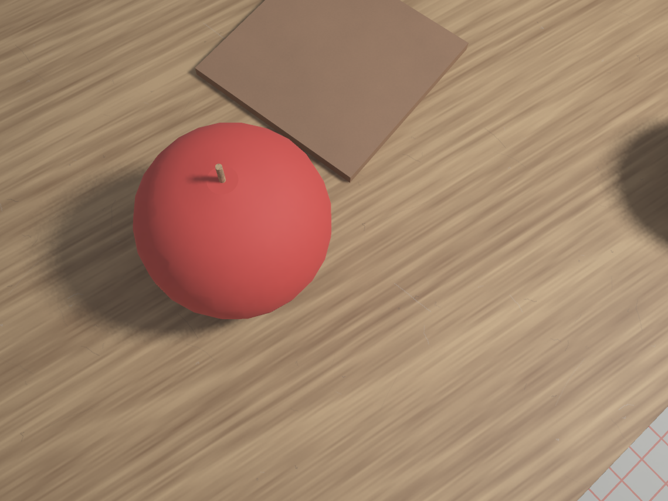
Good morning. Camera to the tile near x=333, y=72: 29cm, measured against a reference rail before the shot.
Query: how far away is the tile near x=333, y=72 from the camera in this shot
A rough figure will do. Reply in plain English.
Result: It's 29cm away.
